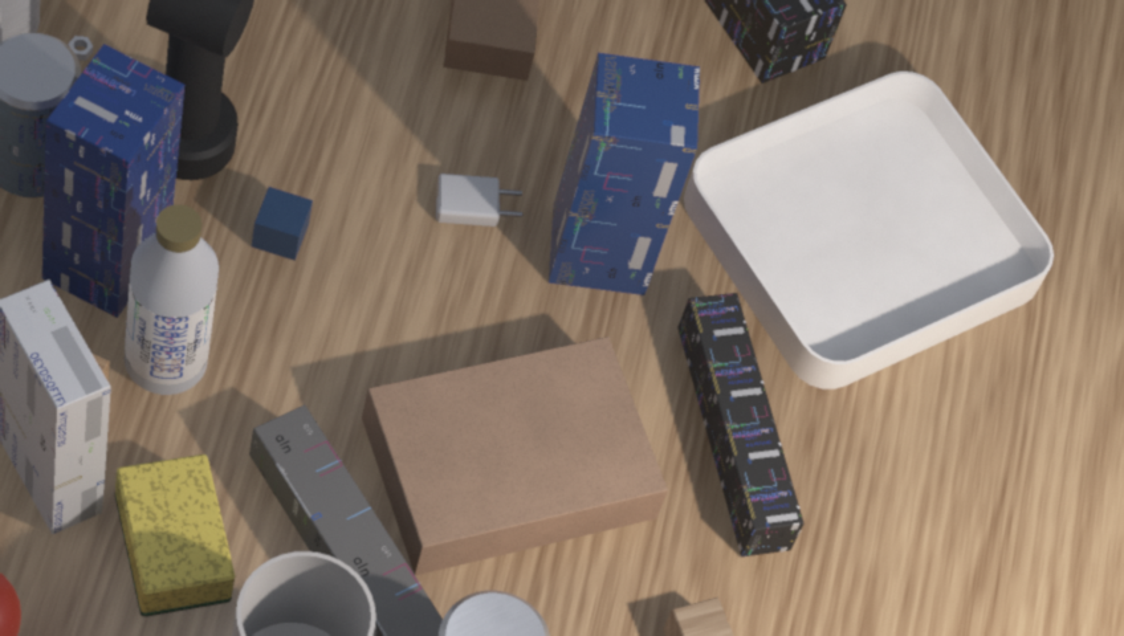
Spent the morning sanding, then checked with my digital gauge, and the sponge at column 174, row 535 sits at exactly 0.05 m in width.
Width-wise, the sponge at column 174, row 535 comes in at 0.05 m.
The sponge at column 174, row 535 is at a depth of 1.55 m.
